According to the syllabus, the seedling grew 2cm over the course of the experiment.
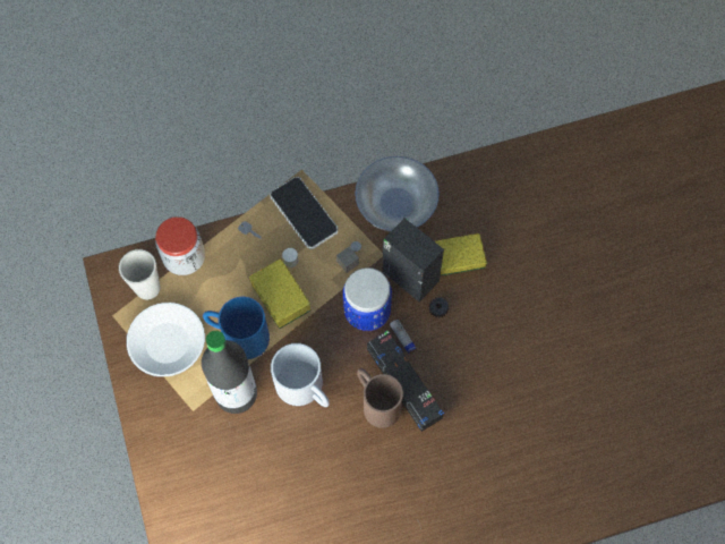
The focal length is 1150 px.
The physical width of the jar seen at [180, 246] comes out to 8cm.
